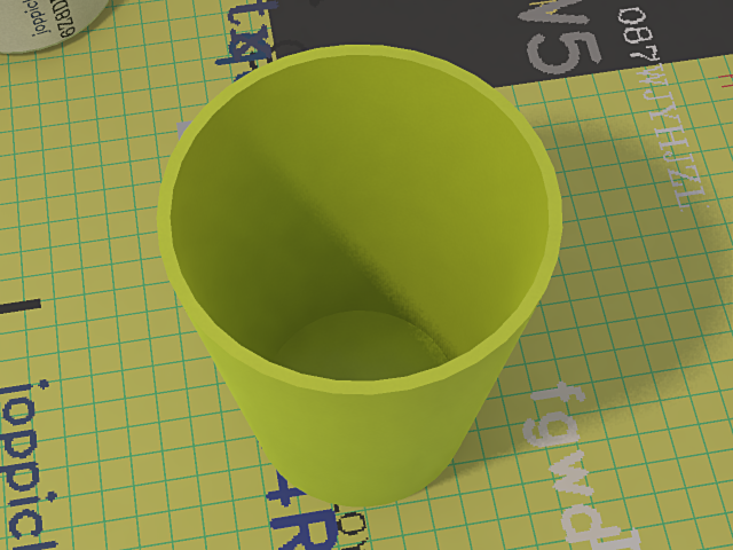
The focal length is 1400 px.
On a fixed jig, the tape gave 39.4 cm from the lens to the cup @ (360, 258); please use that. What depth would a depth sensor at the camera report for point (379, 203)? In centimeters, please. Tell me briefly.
37.3 cm from the camera.

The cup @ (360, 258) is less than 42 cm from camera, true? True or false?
true

